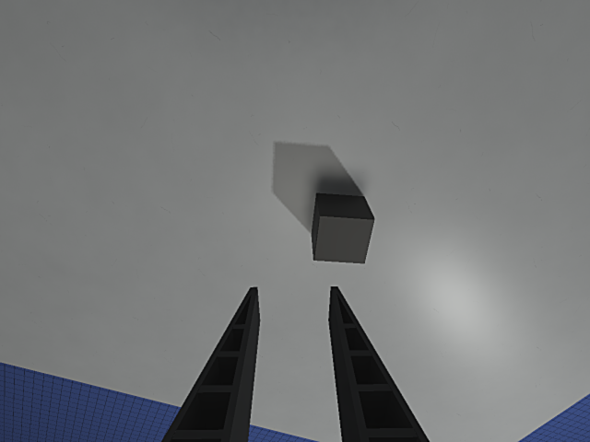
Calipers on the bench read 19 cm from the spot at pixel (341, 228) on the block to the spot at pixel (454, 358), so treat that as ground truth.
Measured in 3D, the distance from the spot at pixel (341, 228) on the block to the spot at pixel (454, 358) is 19 cm.
